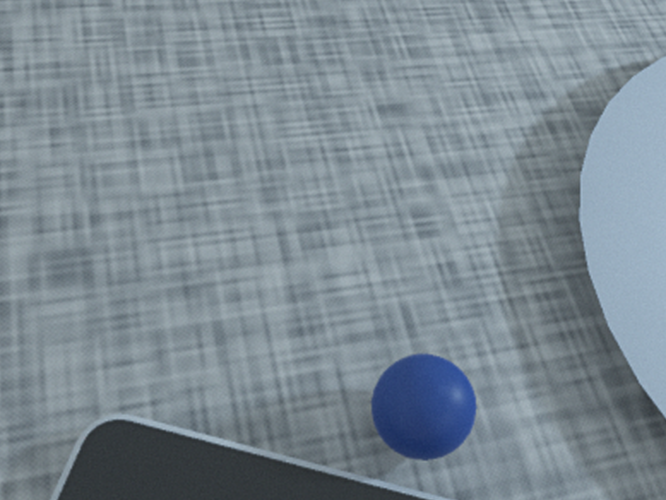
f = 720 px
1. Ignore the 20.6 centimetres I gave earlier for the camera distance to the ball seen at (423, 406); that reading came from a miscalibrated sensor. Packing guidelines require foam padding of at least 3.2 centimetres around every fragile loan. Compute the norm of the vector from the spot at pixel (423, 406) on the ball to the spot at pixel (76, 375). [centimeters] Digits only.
9.7
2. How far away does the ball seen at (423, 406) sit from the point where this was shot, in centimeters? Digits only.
17.9
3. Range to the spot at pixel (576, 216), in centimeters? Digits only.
25.1
